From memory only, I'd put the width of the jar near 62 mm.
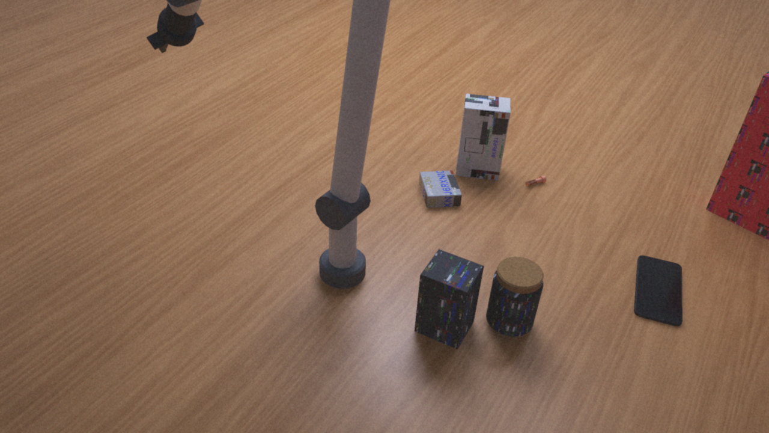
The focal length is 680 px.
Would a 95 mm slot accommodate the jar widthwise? Yes
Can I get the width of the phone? 81 mm
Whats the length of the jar 126 mm
